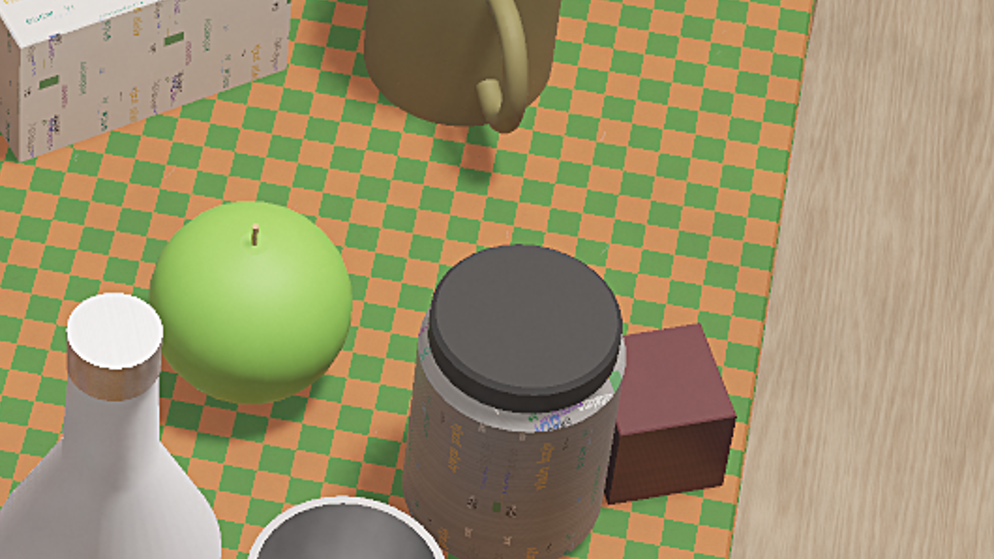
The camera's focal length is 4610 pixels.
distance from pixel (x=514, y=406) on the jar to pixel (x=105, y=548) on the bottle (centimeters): 24
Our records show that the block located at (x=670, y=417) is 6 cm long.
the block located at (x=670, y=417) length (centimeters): 6
